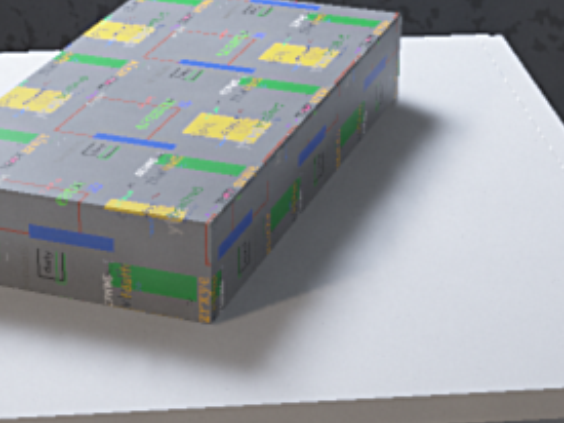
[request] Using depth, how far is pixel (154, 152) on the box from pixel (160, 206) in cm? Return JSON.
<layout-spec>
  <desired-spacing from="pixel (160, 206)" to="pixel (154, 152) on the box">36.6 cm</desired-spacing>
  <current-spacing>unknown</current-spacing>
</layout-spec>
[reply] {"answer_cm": 4.1}
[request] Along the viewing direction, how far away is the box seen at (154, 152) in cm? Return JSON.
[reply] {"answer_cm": 58.1}
